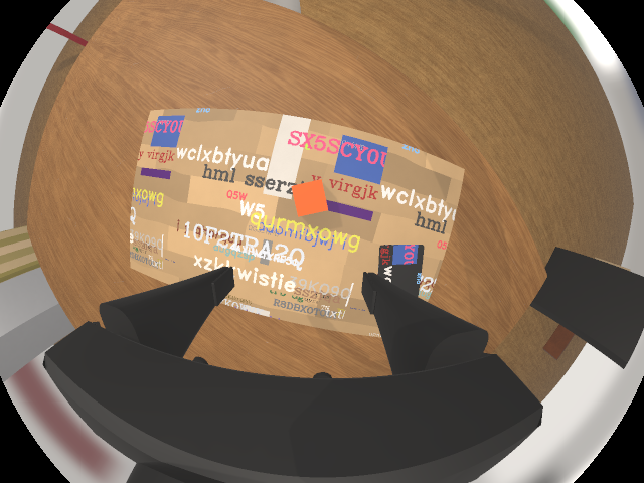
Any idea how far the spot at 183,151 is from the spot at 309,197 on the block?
Roughly 16.8 cm in a straight line.
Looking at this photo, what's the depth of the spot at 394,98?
I'd say 19.9 cm.
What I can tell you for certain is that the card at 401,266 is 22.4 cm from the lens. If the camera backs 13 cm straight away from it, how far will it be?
That would be 35.4 cm.
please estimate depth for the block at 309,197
Depth: 19 cm.
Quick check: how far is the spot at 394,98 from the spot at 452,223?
I get 15.5 cm.
